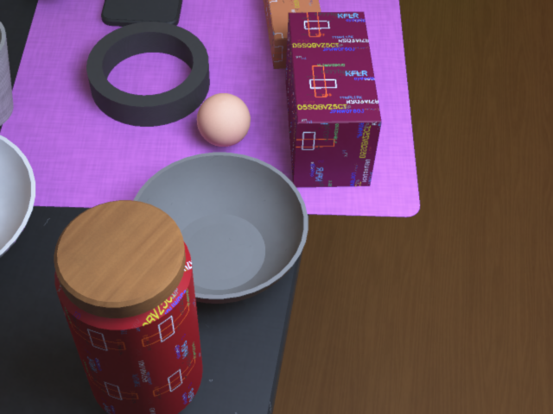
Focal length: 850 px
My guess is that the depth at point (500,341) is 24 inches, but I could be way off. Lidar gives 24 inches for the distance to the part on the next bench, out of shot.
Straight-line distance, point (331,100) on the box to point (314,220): 33 inches.
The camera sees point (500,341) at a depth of 52 inches.
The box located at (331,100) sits 24 inches from the camera.
